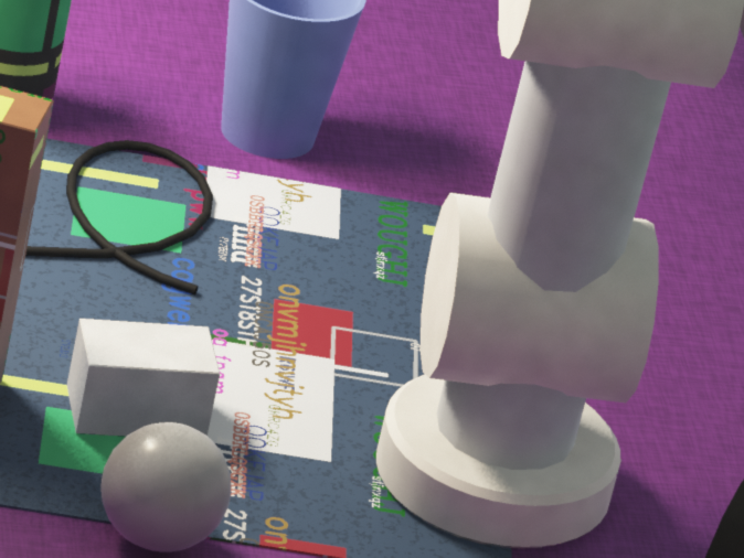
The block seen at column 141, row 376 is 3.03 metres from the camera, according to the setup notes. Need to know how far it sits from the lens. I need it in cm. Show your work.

Depth = 303.0 cm (given)
Answer: 303.0 cm
